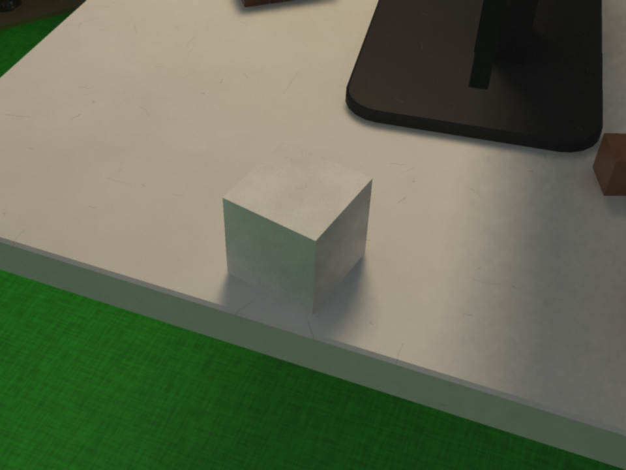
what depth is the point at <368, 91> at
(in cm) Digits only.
56.7
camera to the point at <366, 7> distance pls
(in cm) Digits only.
66.6
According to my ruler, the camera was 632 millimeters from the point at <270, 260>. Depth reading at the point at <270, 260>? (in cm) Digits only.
63.2
